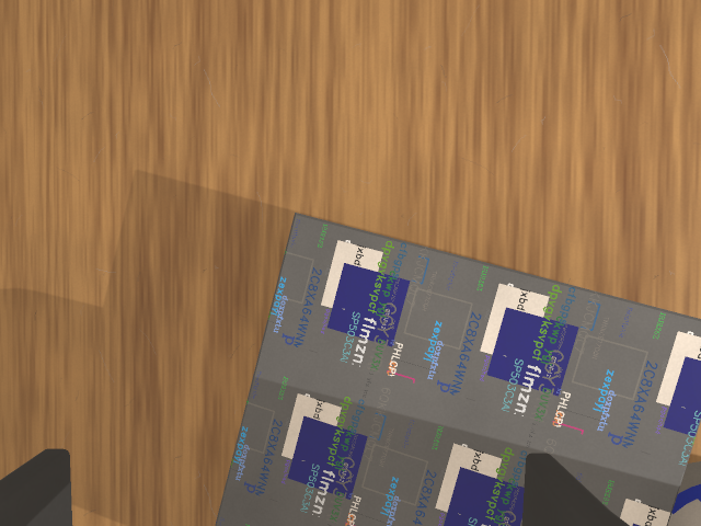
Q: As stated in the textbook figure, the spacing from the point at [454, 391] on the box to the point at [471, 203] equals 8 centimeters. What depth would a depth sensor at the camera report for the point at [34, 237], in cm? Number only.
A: 23.3
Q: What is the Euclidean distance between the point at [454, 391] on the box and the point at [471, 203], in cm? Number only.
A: 8
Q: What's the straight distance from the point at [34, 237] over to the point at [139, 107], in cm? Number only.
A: 8.2
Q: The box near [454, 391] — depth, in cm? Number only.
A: 16.3
